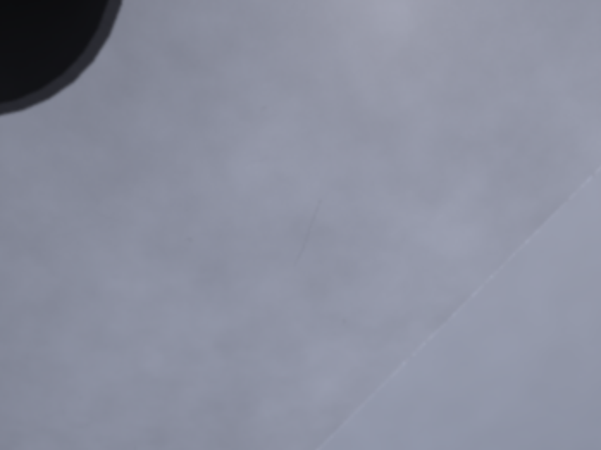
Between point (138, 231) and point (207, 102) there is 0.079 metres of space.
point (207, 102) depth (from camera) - 0.333 metres
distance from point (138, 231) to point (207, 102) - 0.079 metres
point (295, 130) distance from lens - 0.343 metres
